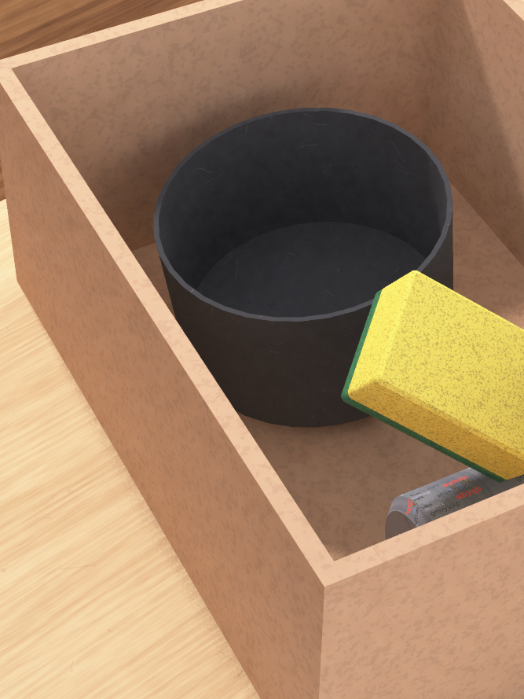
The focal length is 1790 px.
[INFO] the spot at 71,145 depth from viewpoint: 105.9cm
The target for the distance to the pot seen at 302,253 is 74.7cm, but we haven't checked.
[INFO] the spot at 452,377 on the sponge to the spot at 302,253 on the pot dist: 26.4cm
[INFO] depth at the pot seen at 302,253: 111.8cm
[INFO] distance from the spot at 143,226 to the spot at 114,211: 2.7cm
